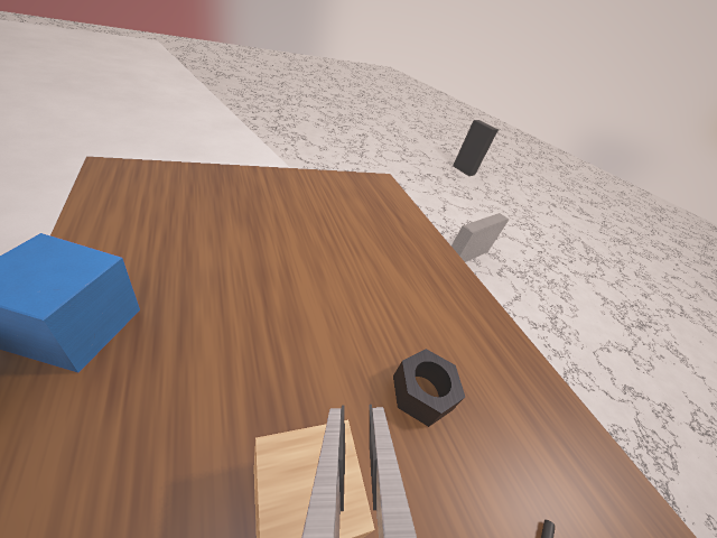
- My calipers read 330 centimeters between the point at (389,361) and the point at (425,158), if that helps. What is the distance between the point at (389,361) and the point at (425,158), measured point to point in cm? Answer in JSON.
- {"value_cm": 330}
